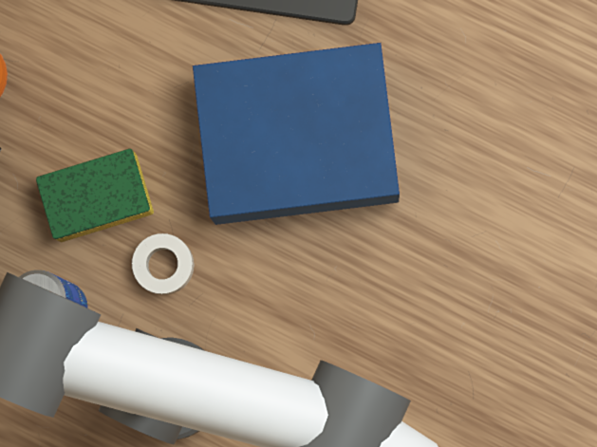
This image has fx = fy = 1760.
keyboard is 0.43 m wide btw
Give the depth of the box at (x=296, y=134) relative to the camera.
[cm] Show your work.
Real size ≈ 18.4 cm
Endpoints: (202, 145), (390, 122)
Size in the image = √((390 - 202)² + (145 - 122)²) = 189 px
Depth = focal length × real size / size in the image = 1760 × 18.4 / 189 = 171.3 cm
